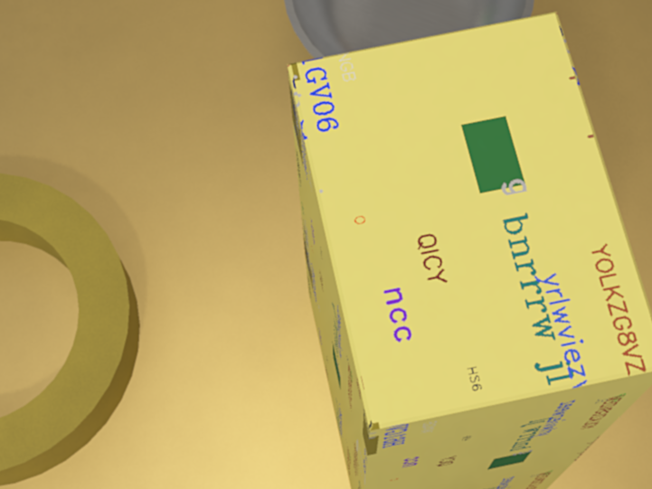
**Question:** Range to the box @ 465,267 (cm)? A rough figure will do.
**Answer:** Around 27 cm

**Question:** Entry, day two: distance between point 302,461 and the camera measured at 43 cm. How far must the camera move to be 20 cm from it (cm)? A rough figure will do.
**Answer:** 23 cm

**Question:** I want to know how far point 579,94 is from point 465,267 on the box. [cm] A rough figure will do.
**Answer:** Around 5 cm

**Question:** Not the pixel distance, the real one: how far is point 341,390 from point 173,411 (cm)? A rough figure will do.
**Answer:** Around 11 cm

